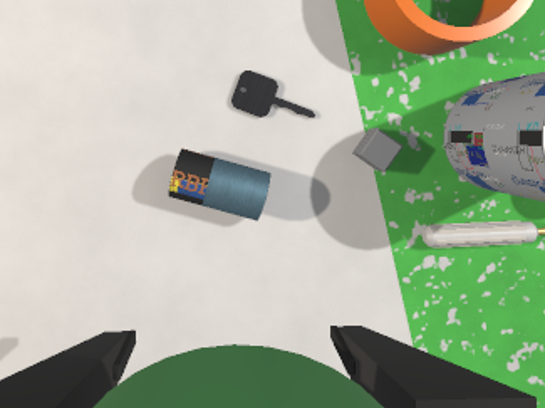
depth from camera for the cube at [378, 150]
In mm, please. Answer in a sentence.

The distance from the camera to the cube at [378, 150] is 311 millimeters.

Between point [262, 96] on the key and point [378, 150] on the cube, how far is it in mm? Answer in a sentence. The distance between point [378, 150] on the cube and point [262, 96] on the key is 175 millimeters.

The direct distance between point [378, 150] on the cube and point [262, 96] on the key works out to 175 millimeters.

